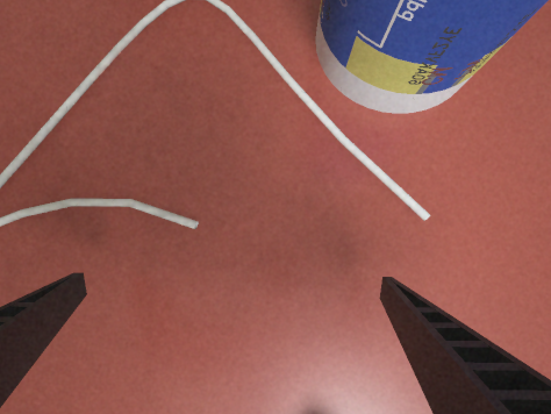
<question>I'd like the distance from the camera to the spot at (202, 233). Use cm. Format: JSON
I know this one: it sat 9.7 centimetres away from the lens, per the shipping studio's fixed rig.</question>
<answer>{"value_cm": 9.7}</answer>
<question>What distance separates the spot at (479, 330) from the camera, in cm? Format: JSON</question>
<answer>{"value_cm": 9.1}</answer>
